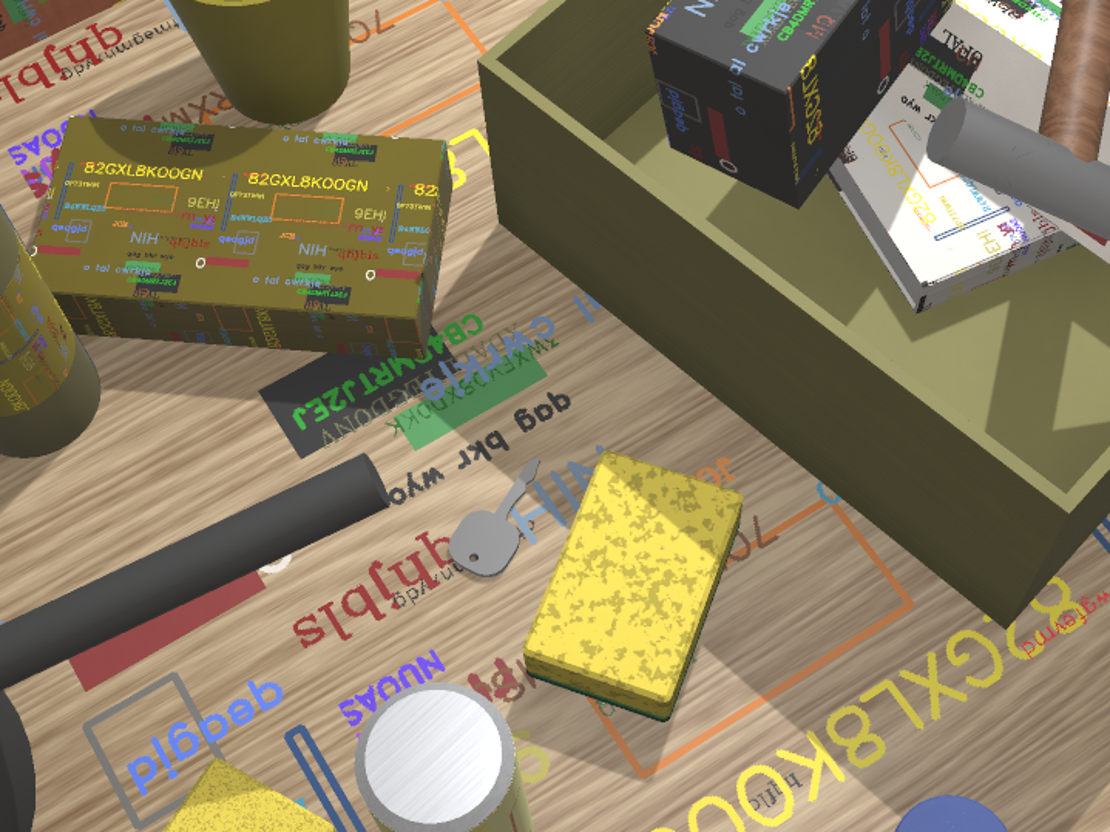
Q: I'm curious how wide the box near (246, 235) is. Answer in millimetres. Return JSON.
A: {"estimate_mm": 102}
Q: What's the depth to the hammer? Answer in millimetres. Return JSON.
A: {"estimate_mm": 687}
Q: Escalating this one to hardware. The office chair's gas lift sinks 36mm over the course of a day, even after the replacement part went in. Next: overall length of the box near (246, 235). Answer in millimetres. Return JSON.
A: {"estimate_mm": 181}
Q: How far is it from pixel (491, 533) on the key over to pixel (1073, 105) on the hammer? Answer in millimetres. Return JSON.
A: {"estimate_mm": 297}
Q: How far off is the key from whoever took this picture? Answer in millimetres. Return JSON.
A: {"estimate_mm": 744}
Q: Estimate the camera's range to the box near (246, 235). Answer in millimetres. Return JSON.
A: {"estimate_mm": 773}
